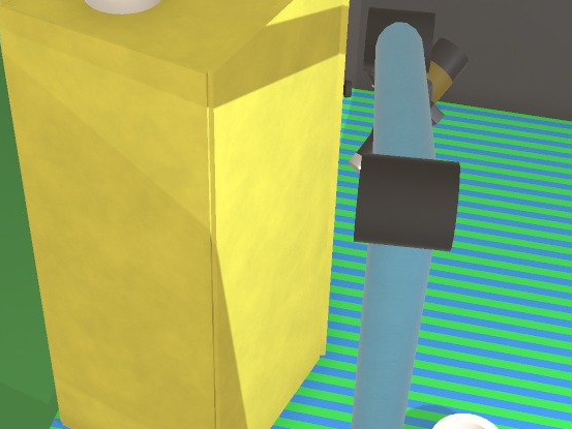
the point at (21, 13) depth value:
1.21 meters
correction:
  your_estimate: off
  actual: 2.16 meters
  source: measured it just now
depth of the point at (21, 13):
2.16 meters
